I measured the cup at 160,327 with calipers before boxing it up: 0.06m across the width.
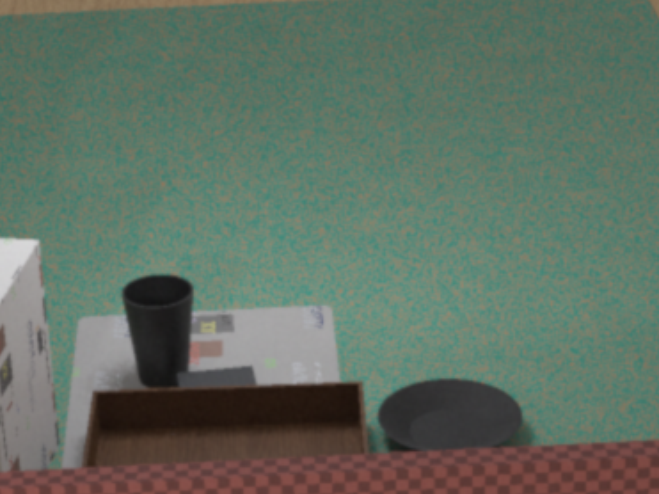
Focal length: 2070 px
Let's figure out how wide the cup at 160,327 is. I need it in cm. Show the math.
Real size = 6.0 cm (from the question)
So the width is 6.0 cm.
